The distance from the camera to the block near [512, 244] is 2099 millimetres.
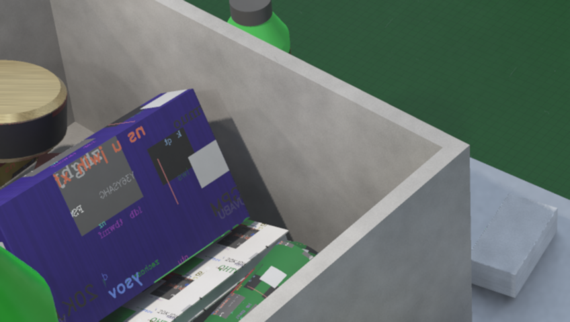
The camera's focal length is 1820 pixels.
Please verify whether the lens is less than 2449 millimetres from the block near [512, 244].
Yep
